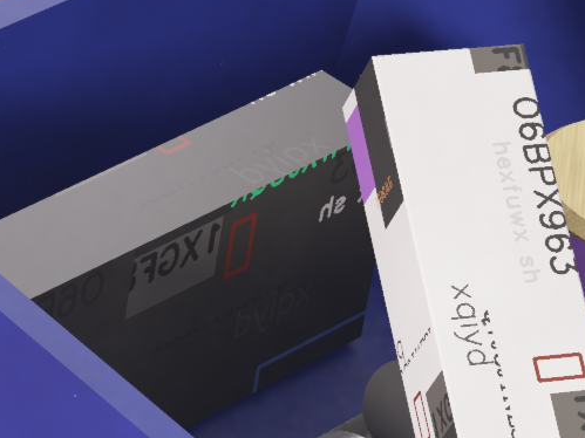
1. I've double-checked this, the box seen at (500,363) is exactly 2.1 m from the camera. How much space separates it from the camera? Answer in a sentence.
It's 2.1 m, as stated.
